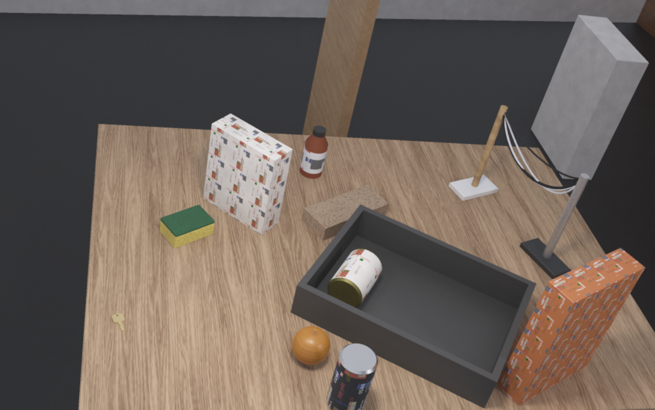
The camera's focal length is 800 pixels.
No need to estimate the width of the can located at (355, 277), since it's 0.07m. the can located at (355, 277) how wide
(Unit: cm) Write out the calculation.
Physical size ≈ 7.0 cm (given)
So the width is 7.0 cm.
